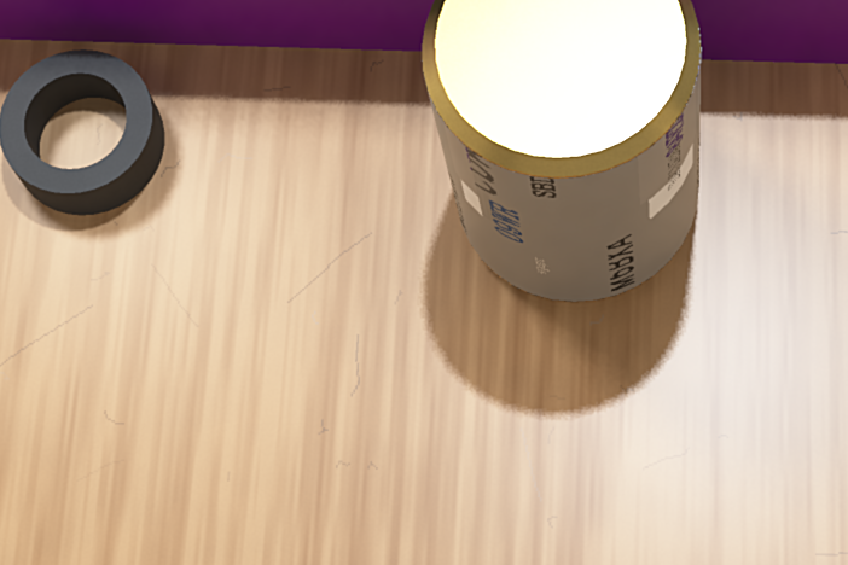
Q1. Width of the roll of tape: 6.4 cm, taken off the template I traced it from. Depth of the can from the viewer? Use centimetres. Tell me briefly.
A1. It's 82.6 cm away.

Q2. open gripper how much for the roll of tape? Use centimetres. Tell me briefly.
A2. Using the given value, 6.4 cm.

